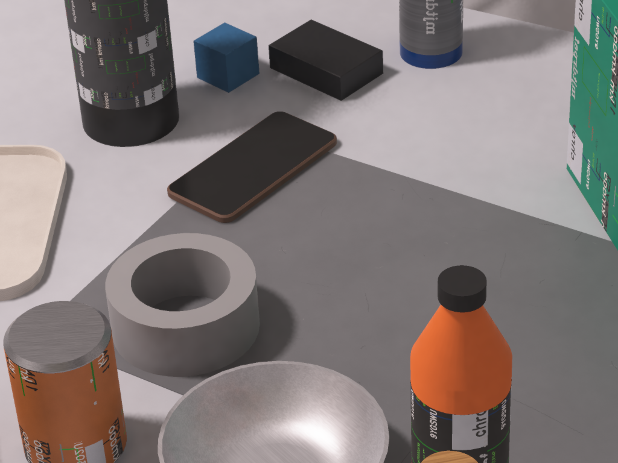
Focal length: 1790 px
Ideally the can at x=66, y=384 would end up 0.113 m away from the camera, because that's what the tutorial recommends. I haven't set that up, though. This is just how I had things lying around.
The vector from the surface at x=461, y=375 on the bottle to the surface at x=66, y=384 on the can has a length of 0.276 m.
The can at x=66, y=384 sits 1.208 m from the camera.
